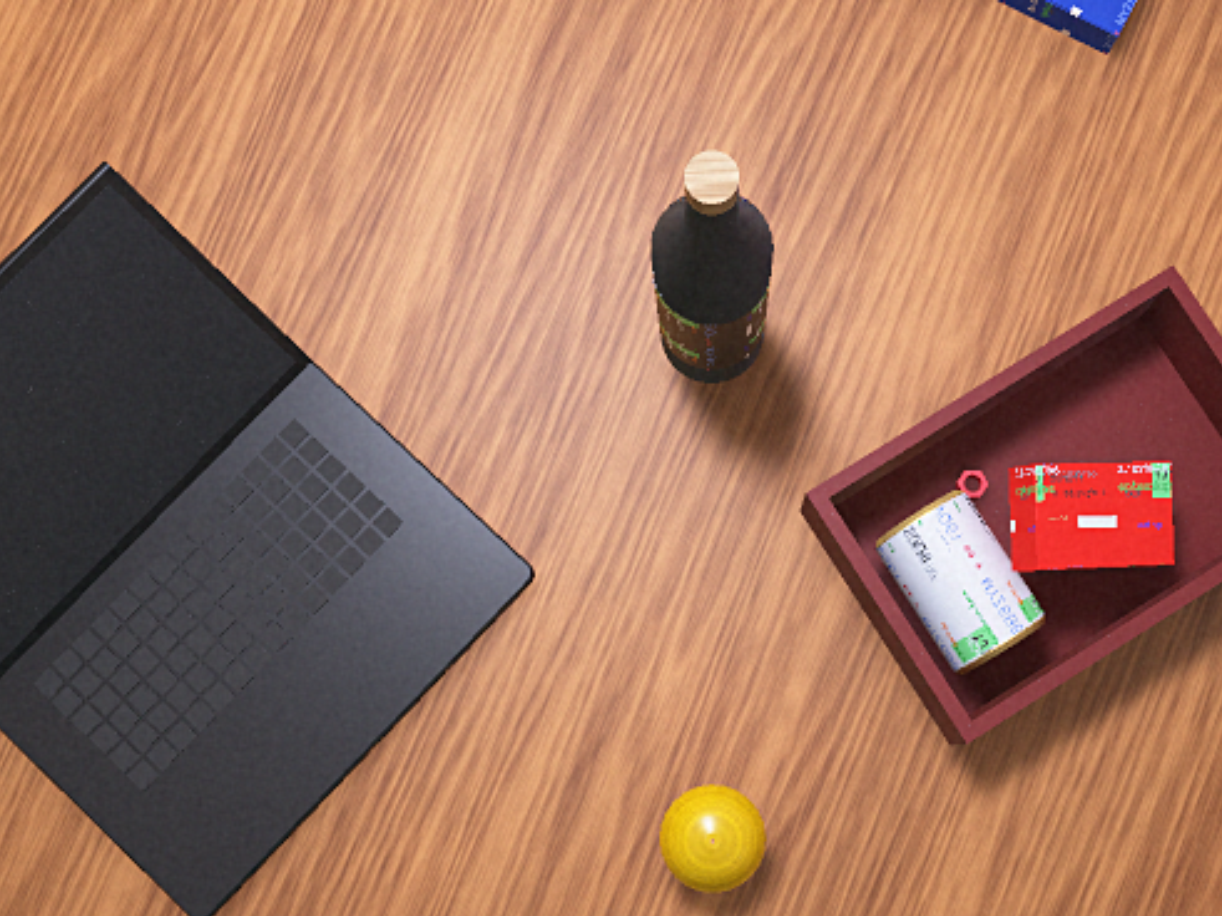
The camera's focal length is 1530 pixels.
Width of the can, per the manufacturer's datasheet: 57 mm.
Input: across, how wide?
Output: 57 mm
